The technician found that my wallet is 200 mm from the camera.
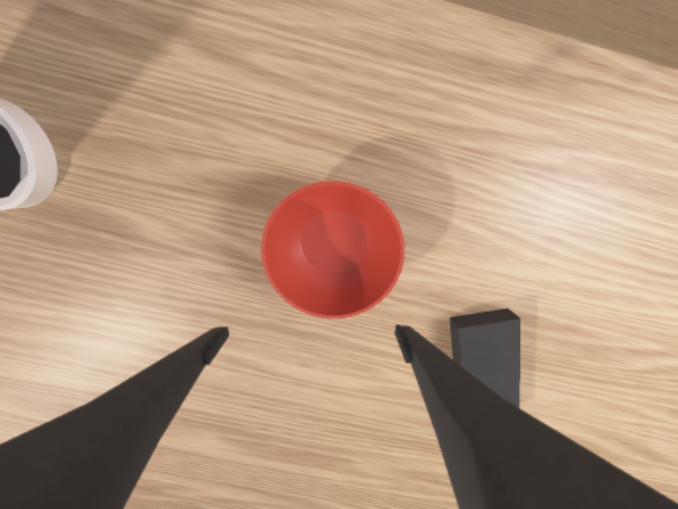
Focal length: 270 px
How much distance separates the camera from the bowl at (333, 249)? 247 mm.
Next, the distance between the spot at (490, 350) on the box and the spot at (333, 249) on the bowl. 178 mm.
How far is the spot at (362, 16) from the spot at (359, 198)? 132 mm.
